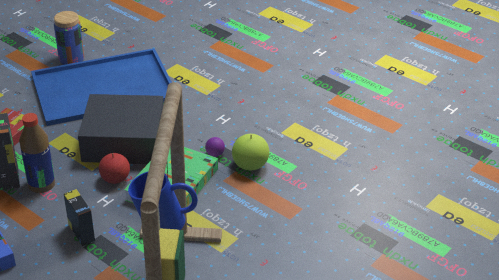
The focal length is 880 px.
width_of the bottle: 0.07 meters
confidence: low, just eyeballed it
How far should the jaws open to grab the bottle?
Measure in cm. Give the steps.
Distance from the camera ≈ 177.5 cm
Endpoints: (22, 155), (50, 150)
Span in pixels = sqrt((50 - 22)^2 + (155 - 150)^2) = 28 px
Physical span = distance from the camera * span in pixels / focal length = 177.5 * 28 / 880 = 5.6 cm
